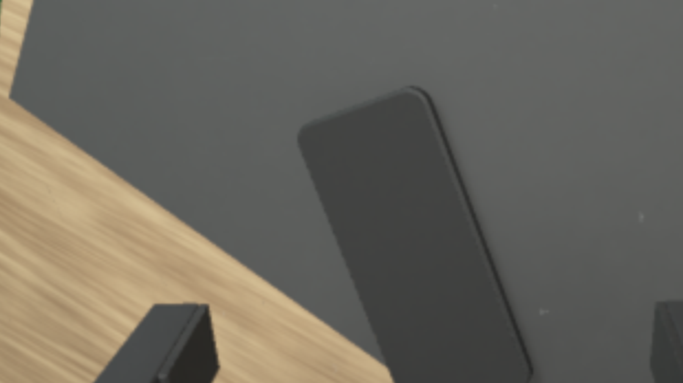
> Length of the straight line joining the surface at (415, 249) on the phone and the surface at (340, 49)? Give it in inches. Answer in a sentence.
Measured point to point, the surface at (415, 249) on the phone and the surface at (340, 49) are 4.2 inches apart.
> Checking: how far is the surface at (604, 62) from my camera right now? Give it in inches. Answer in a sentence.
The camera depth at the surface at (604, 62) is 11.6 inches.
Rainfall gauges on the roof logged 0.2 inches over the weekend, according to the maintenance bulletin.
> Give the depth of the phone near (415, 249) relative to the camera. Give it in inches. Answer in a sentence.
The z-distance from the camera to the phone near (415, 249) is 14.2 inches.
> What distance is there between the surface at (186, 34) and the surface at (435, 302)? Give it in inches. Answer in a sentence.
Taking depth into account, the surface at (186, 34) and the surface at (435, 302) are 7.6 inches apart.
